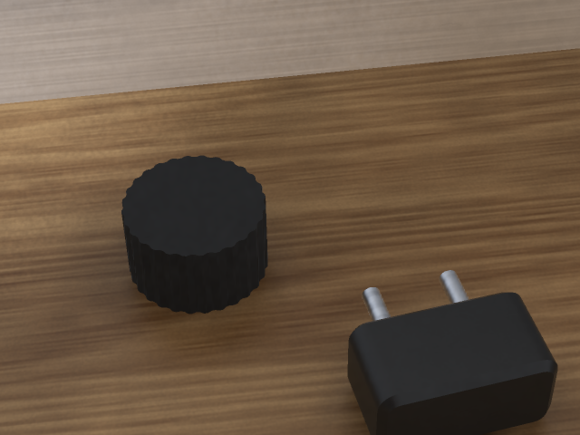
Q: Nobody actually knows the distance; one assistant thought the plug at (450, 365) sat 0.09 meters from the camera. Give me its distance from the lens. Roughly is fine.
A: I'd say 0.28 meters.
